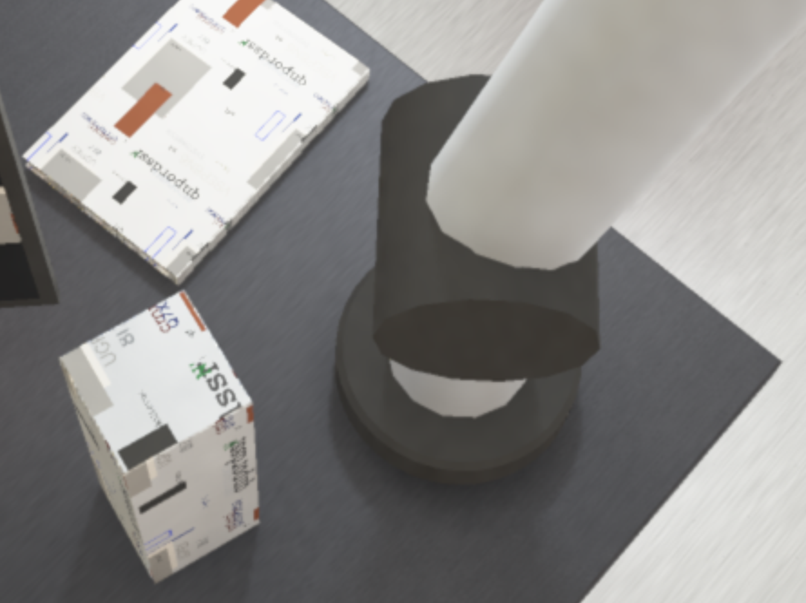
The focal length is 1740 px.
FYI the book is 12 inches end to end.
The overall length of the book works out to 12 inches.
